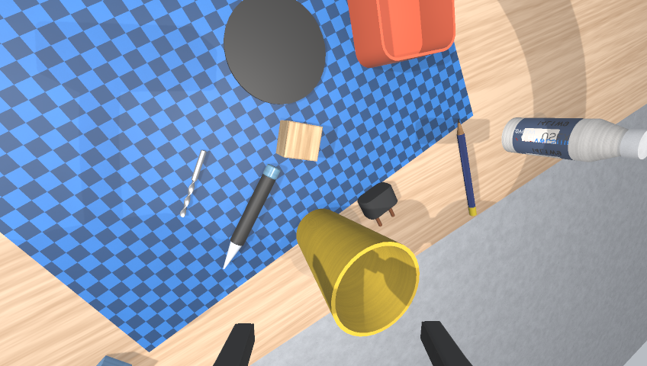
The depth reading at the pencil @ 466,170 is 36 centimetres.
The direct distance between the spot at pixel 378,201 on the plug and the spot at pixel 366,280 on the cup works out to 8.1 centimetres.
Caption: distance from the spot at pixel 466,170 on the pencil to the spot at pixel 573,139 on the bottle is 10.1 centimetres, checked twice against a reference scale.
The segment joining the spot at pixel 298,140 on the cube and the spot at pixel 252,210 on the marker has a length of 7.1 centimetres.
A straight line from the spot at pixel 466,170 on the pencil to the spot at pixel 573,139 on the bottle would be 10.1 centimetres long.
